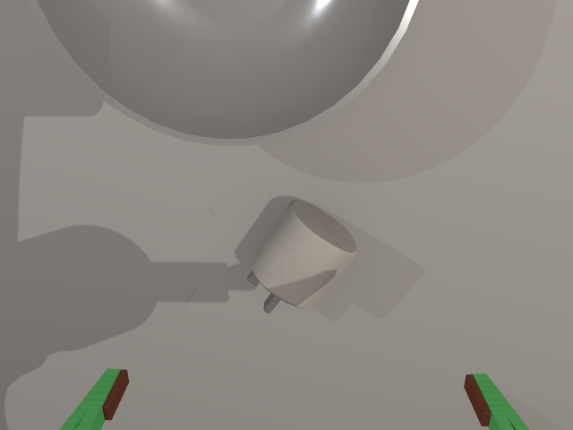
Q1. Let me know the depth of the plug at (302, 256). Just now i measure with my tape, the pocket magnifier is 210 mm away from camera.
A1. Approx. 229 mm.

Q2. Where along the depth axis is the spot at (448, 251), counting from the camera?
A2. Approx. 271 mm.

